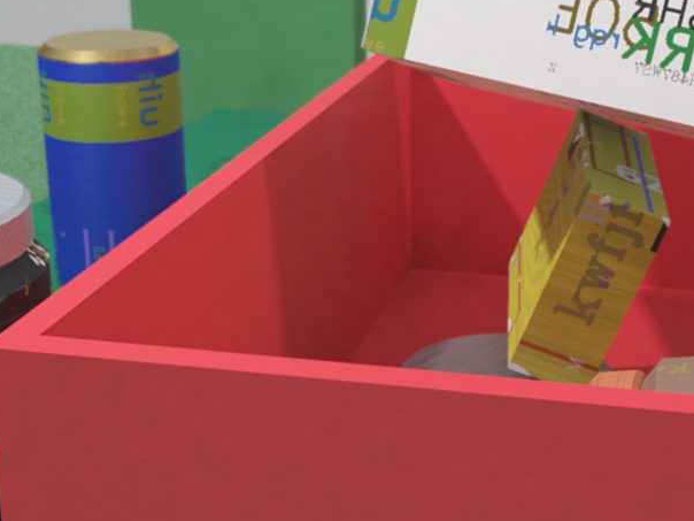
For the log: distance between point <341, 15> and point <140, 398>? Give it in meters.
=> around 2.23 m
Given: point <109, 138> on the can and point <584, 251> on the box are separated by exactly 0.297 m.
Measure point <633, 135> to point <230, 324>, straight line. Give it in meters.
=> around 0.19 m
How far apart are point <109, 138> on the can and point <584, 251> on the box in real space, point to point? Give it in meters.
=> 0.297 m
